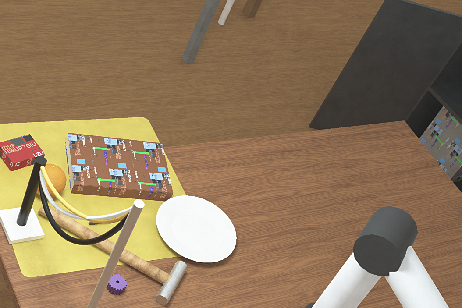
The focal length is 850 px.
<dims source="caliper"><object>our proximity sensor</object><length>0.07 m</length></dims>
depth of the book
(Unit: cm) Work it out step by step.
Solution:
True size ≈ 23.8 cm
Endpoints: (67, 162), (168, 171)
Size in the image = √((168 − 67)² + (171 − 162)²) = 101 px
Distance from the camera = focal length × true size ÷ size in the image = 850 × 23.8 ÷ 101 = 200.3 cm
